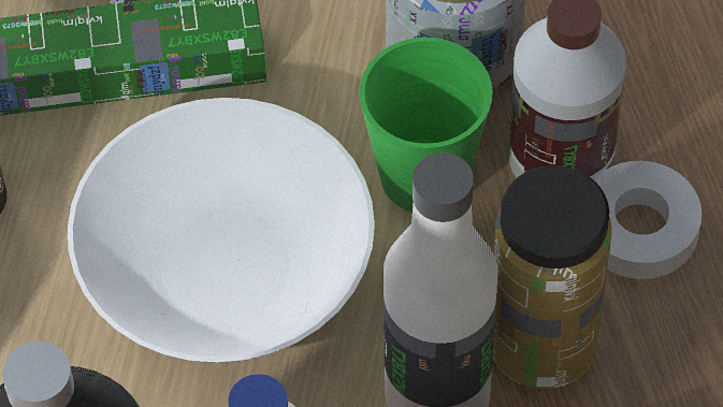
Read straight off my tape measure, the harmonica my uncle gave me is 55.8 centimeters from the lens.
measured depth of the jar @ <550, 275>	139.7 centimeters.
